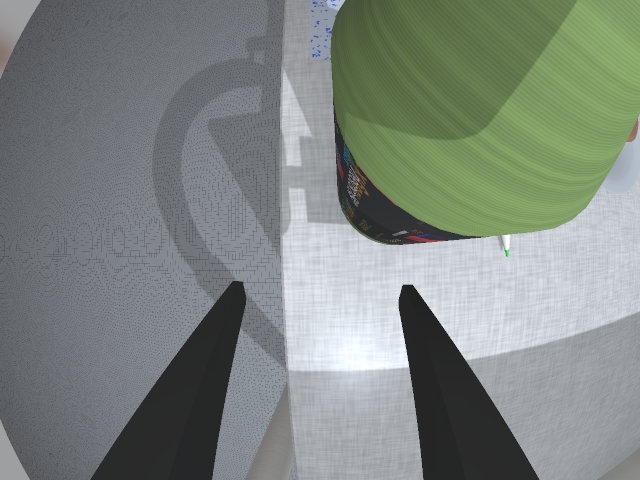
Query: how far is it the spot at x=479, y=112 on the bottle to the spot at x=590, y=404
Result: about 32.4 cm
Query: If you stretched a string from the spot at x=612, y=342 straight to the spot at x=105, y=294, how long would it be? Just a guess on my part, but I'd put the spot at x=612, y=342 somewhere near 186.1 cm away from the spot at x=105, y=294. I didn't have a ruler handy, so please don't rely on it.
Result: about 173.4 cm
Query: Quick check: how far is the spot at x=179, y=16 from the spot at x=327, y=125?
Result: about 188.2 cm
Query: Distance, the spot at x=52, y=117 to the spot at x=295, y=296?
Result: about 244.4 cm
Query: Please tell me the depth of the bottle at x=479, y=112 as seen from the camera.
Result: about 2.7 cm
